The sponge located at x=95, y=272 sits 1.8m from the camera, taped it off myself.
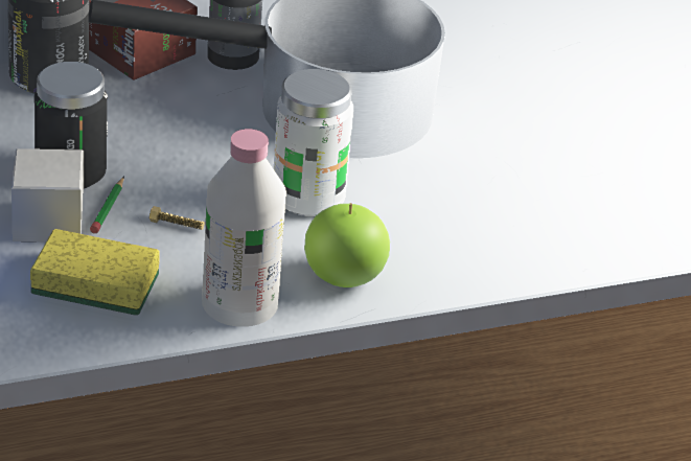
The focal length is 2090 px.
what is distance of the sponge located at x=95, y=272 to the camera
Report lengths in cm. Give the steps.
Depth ≈ 180.0 cm, as given
There's nothing to calculate: the depth is 180.0 cm.
